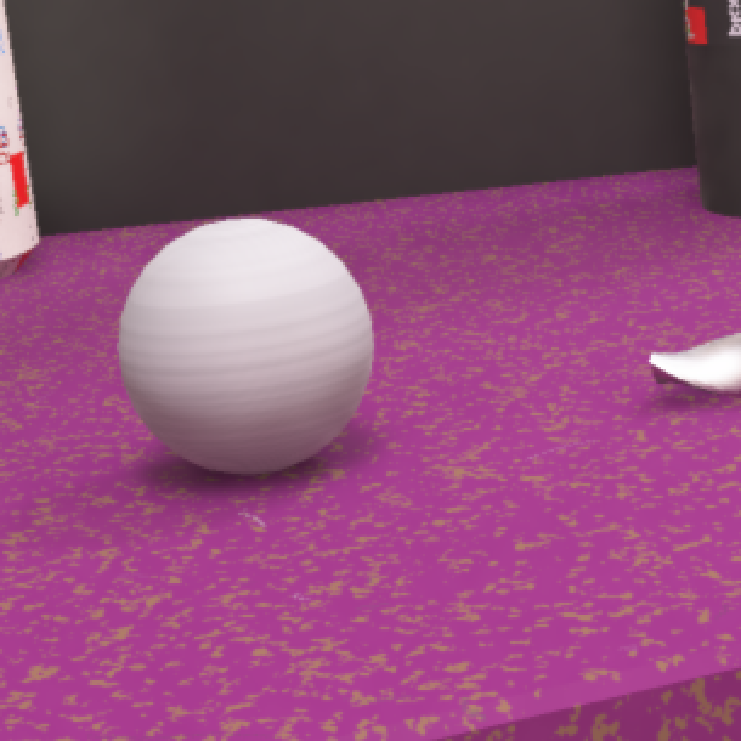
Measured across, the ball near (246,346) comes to 1.5 inches.
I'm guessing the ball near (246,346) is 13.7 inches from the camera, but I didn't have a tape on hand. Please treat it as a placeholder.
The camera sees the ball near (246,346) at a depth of 13.3 inches.
